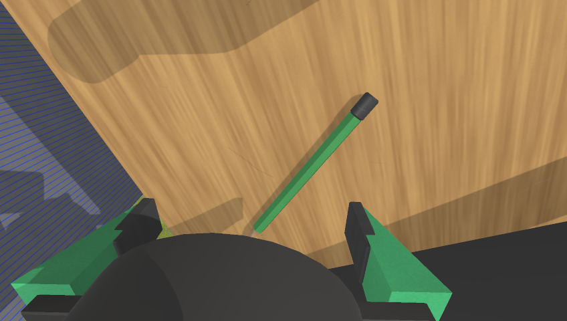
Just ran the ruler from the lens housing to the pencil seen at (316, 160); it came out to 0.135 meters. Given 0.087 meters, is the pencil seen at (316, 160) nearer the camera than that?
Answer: Nope.
